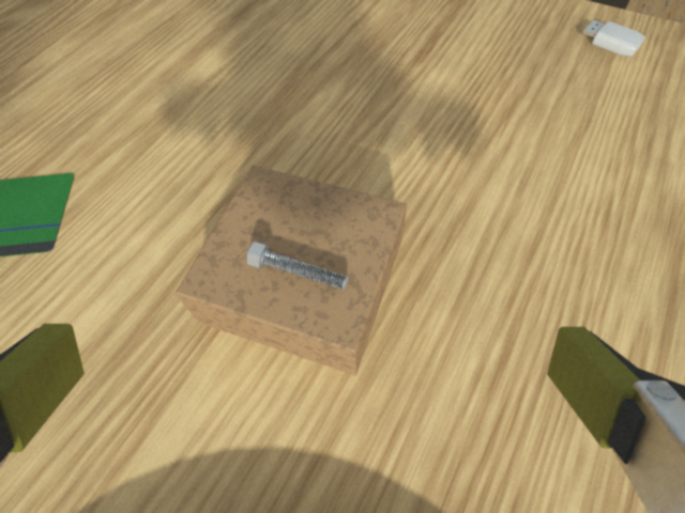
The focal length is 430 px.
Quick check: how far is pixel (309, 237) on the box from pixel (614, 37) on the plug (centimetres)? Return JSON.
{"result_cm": 25.8}
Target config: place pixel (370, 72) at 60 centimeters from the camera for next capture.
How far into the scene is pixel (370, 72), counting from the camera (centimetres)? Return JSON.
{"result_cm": 28.9}
